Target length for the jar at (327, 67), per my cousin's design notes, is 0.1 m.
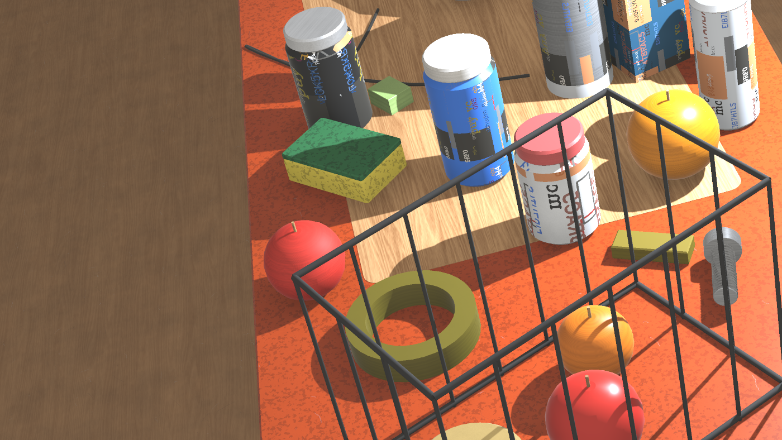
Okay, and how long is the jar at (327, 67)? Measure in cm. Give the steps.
Depth: about 159.5 cm
Endpoints: (310, 8), (339, 122)
Size in pixels = sqrt((339 - 310)^2 + (122 - 8)^2) = 118 px
Focal length: about 1640 px
Physical size = depth * size in pixels / focal length = 159.5 * 118 / 1640 = 11.5 cm
